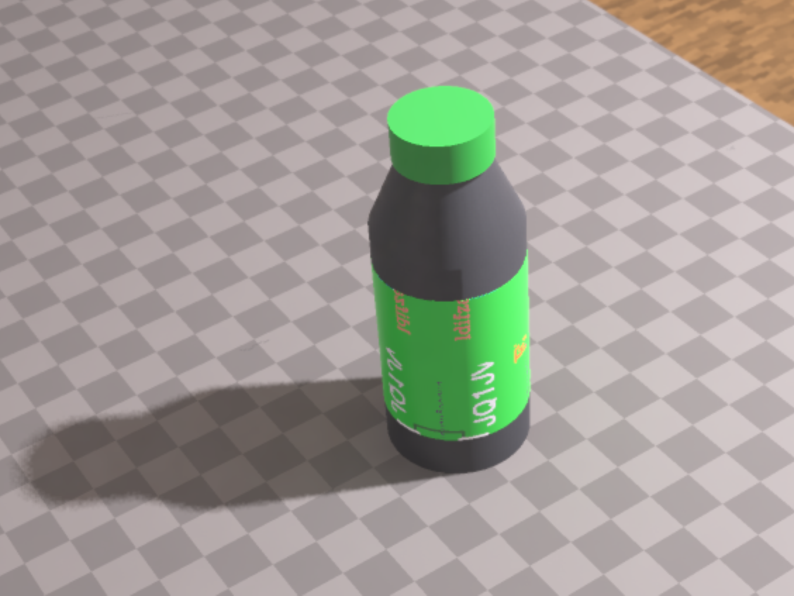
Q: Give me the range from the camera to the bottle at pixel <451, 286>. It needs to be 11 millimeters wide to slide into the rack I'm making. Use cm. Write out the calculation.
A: Physical size ≈ 4.5 cm
Opposite edges: (373, 282), (526, 276)
Apparent size = √((526 - 373)² + (282 - 276)²) = 153 px
Focal length ≈ 1640 px
Depth = focal length × physical size / apparent size = 1640 × 4.5 / 153 = 48.2 cm
